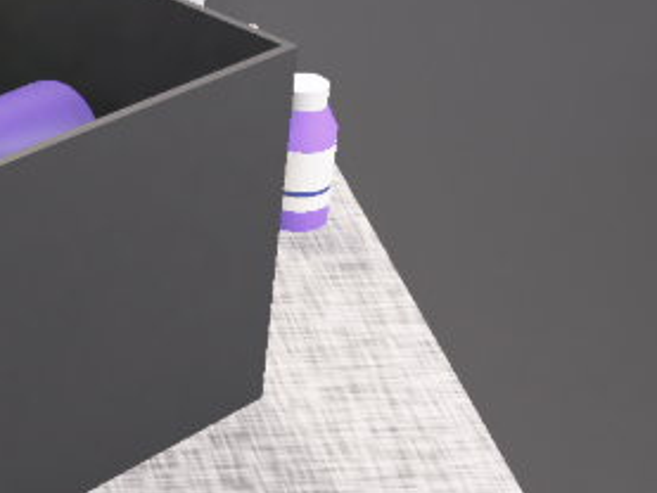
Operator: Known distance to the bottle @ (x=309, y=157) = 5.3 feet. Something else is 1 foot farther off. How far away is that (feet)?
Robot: 6.3 feet.
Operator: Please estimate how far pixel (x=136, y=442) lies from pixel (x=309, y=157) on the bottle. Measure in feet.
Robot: 1 foot.
